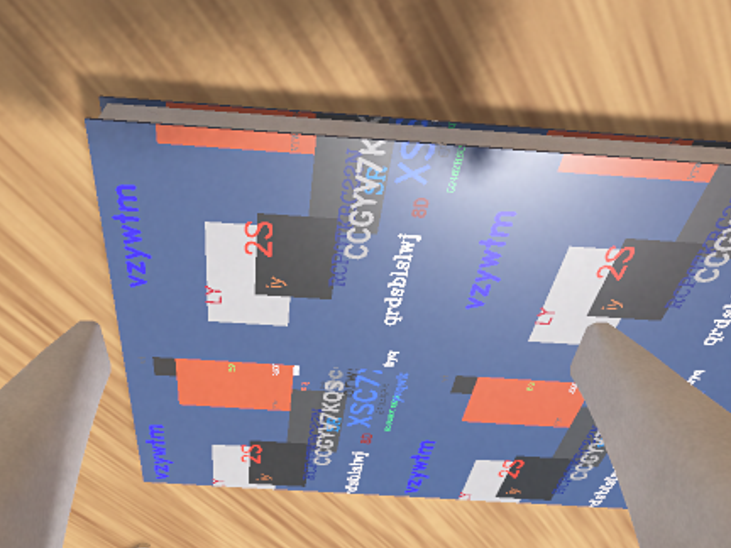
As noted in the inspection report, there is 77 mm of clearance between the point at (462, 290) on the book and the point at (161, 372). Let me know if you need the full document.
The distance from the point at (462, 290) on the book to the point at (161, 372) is 77 mm.
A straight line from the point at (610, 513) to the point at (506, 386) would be 96 mm long.
